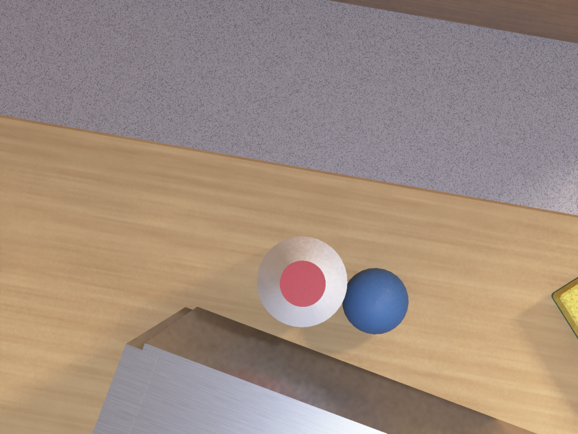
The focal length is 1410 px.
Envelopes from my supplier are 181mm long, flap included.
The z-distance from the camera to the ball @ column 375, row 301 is 1029mm.
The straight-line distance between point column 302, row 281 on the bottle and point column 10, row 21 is 1067mm.
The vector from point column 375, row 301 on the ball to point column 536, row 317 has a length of 137mm.
